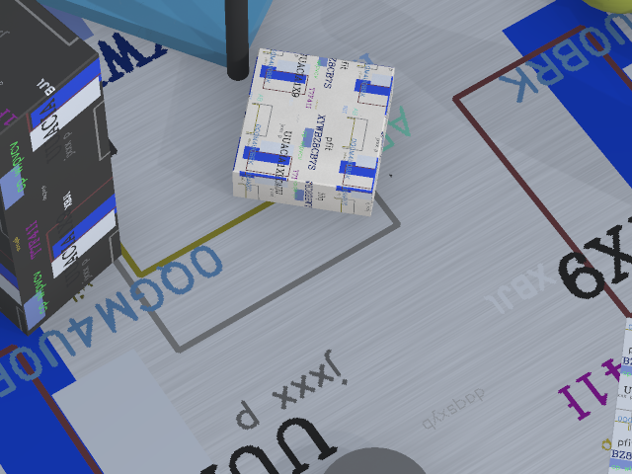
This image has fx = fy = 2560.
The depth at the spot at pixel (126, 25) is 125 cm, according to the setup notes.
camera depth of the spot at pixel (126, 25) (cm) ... 125
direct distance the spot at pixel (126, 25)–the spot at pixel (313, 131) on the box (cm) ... 12
